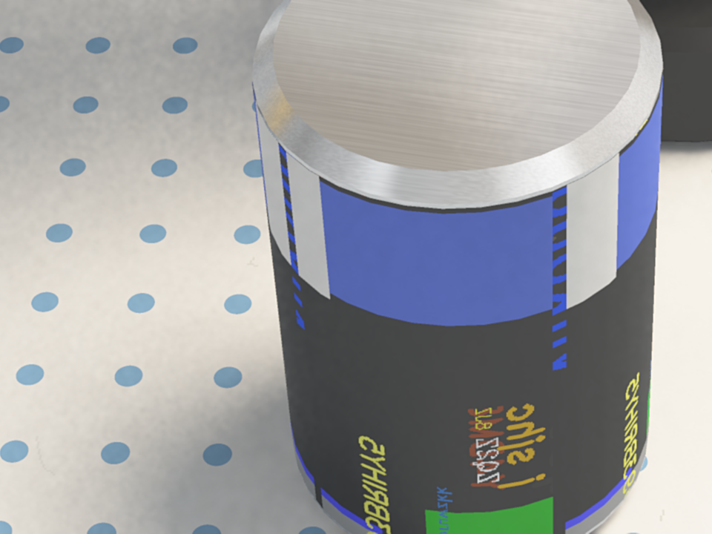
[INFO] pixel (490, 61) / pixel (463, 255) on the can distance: 36 millimeters
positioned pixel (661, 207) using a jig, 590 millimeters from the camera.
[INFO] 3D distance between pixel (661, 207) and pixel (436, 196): 157 millimeters
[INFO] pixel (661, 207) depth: 590 millimeters
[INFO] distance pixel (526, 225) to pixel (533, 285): 16 millimeters
